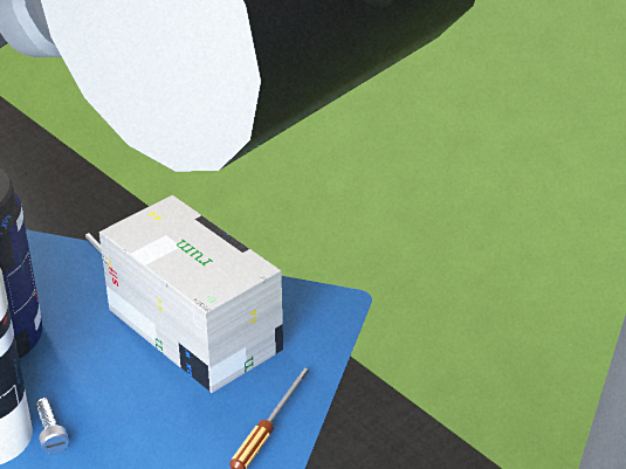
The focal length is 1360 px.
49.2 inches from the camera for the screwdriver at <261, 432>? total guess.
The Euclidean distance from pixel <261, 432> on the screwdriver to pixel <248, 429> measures 0.8 inches.
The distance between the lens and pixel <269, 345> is 38.8 inches.
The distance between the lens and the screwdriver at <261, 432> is 36.1 inches.
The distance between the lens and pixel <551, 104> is 97.9 inches.
